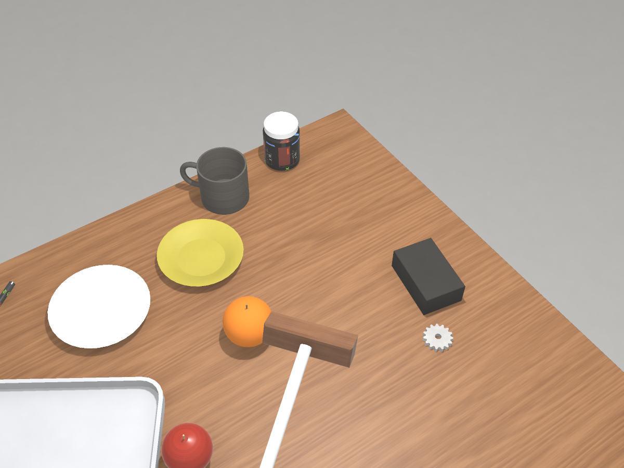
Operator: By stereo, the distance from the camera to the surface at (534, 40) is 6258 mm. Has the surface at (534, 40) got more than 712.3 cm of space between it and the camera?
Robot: no
